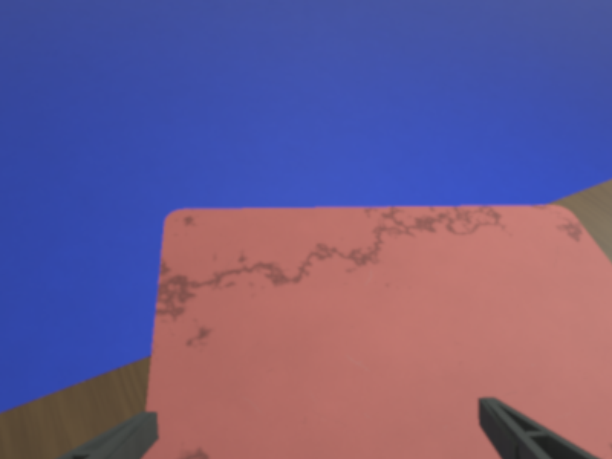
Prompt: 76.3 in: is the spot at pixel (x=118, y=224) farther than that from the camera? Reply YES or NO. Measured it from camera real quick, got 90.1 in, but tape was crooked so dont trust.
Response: NO.

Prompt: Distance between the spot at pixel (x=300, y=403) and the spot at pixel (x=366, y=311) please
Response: 2.5 in.

